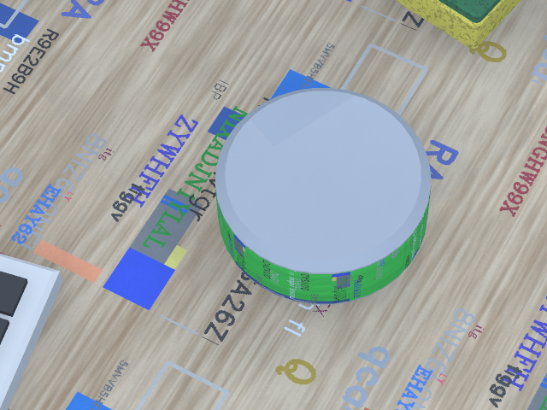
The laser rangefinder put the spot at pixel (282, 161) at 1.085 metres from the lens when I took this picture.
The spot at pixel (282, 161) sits 1.085 metres from the camera.
